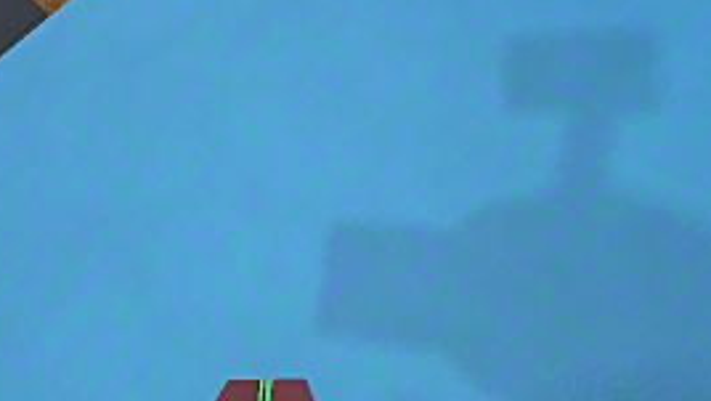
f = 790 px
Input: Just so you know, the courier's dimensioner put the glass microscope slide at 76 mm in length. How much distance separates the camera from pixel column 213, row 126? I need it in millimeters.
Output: 364
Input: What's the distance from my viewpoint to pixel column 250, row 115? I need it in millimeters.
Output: 358
